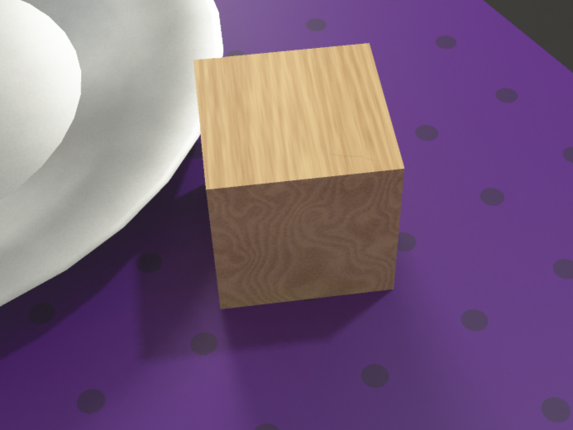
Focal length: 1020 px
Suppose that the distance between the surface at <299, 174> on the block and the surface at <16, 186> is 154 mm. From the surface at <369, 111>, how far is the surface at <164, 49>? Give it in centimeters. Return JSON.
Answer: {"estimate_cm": 14.6}
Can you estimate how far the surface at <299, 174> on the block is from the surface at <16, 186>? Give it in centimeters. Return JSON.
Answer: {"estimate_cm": 15.4}
